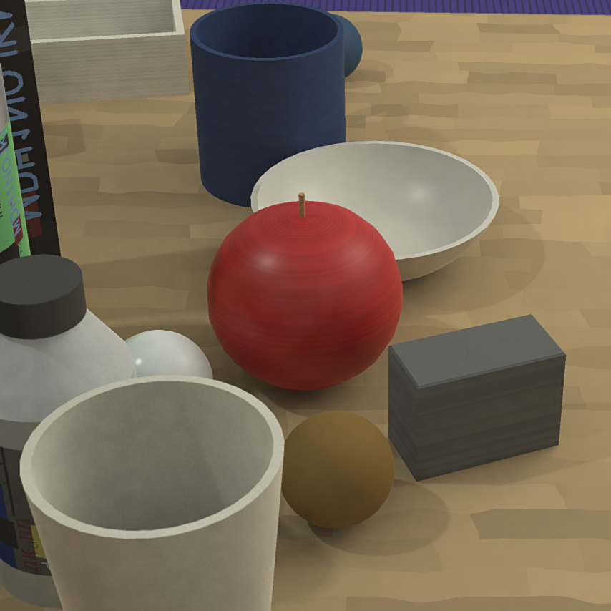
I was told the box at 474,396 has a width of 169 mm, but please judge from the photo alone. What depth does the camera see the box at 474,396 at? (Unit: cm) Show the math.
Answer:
Physical span ≈ 7.1 cm
Opposite edges: (388, 416), (564, 377)
Span in pixels = √((564 − 388)² + (416 − 377)²) = 180 px
Focal length ≈ 1450 px
Distance from the camera = focal length × physical span ÷ span in pixels = 1450 × 7.1 ÷ 180 = 57.2 cm
